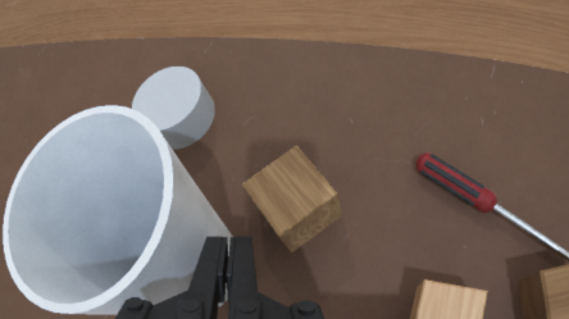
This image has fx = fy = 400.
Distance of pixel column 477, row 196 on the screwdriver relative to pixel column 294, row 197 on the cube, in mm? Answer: 92 millimetres
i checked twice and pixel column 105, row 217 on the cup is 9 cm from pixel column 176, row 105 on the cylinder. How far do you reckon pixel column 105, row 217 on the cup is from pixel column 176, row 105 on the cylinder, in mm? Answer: 90 millimetres
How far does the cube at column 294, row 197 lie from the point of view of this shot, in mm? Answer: 192 millimetres
